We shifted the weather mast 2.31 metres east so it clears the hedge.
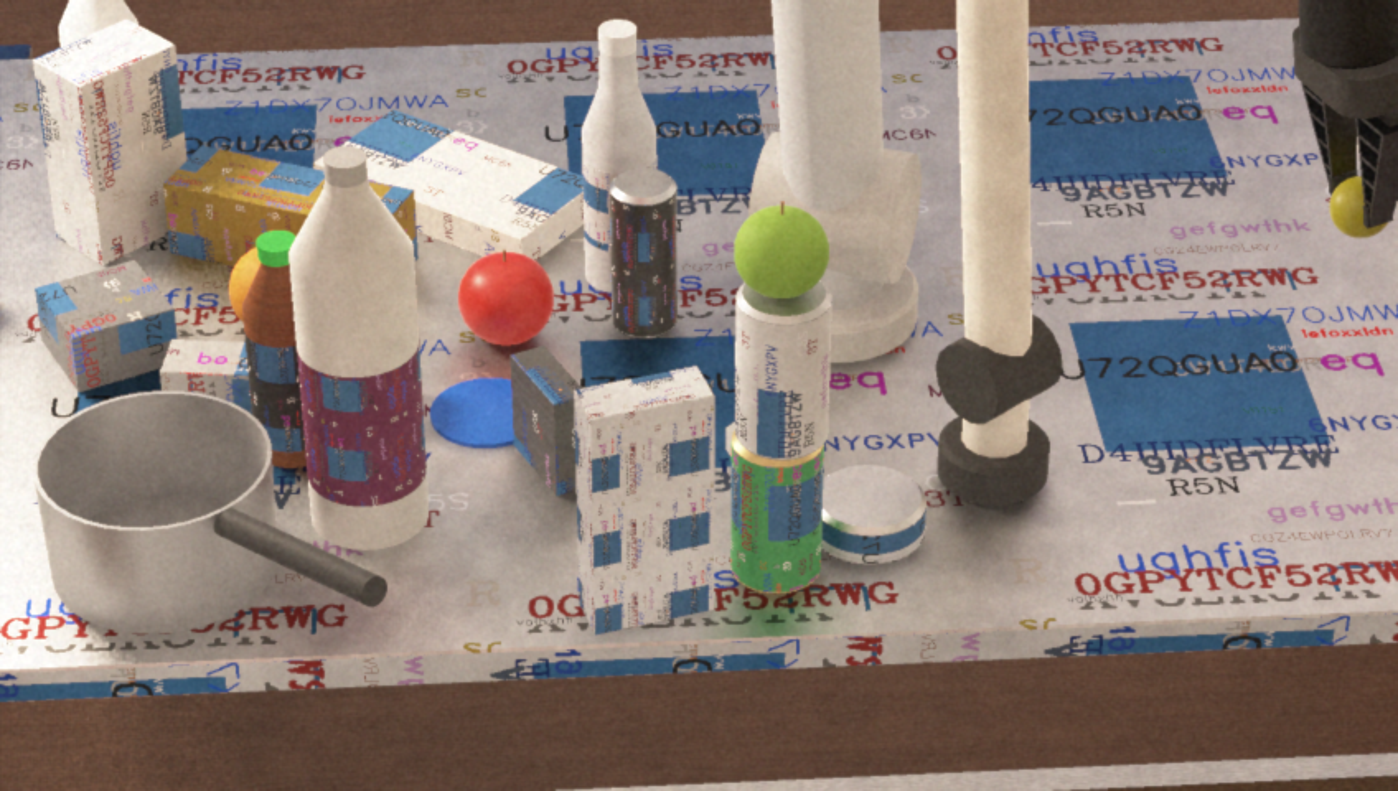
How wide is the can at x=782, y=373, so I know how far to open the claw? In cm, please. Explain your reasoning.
Depth: about 226.7 cm
Edge pixels: (736, 371), (828, 371)
Span in pixels = 828 - 736 = 92 px
Focal length: about 3270 px
Real span = depth * span in pixels / focal length = 226.7 * 92 / 3270 = 6.4 cm
